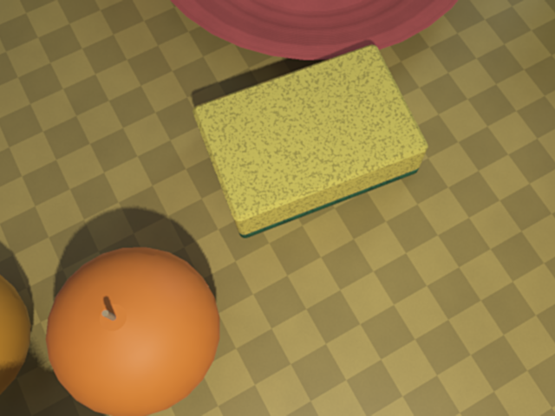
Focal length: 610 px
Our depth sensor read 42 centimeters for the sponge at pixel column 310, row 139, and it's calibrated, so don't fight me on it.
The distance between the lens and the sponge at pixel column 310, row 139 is 42 centimeters.
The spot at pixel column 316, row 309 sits 43 centimeters from the camera.
